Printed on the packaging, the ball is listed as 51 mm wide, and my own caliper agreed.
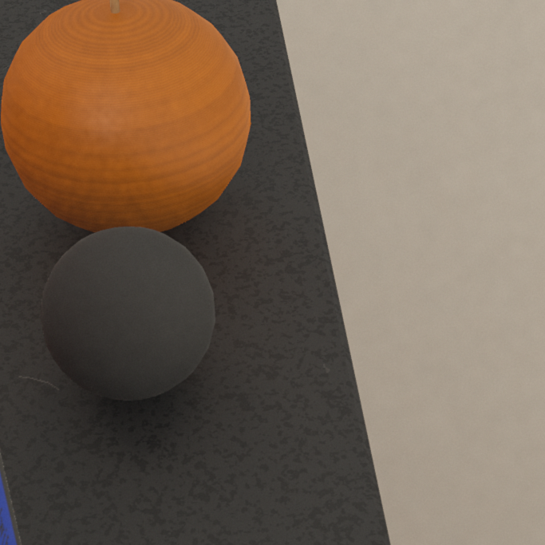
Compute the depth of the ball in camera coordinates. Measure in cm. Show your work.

Real size ≈ 5.1 cm, as given
Endpoints: (41, 313), (214, 313)
Size in the image = 214 − 41 = 173 px
Focal length ≈ 1270 px
Distance = focal length × real size / size in the image = 1270 × 5.1 / 173 = 37.4 cm
